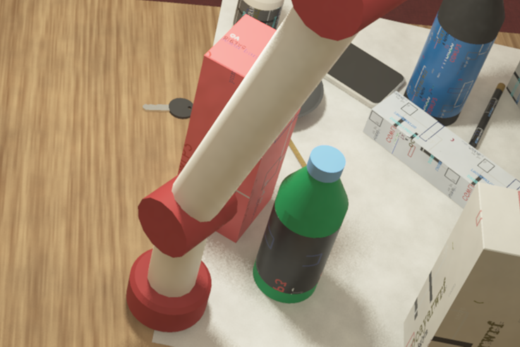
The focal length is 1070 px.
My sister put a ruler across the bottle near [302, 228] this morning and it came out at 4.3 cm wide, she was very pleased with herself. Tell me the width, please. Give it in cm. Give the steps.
Real size = 4.3 cm (from the question)
There's nothing to calculate: the width is 4.3 cm.
